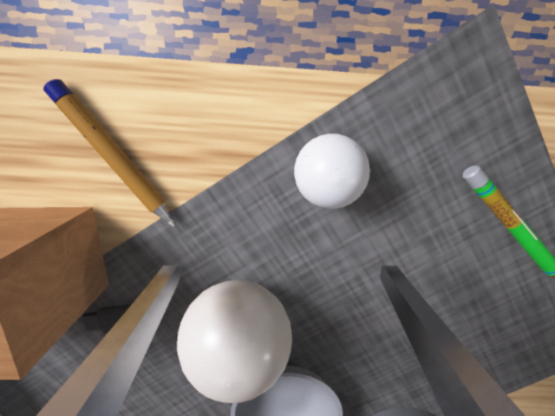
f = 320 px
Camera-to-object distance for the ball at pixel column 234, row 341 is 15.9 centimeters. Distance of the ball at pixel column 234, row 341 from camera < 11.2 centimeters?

no

